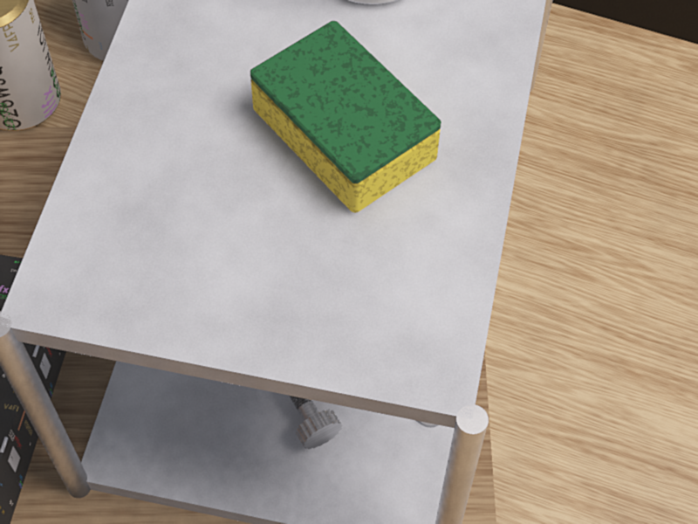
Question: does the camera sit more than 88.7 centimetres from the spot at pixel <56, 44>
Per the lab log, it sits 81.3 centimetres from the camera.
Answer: nope

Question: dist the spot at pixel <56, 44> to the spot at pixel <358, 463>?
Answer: 36 centimetres

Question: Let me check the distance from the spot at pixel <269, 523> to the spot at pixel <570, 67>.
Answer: 36.5 centimetres

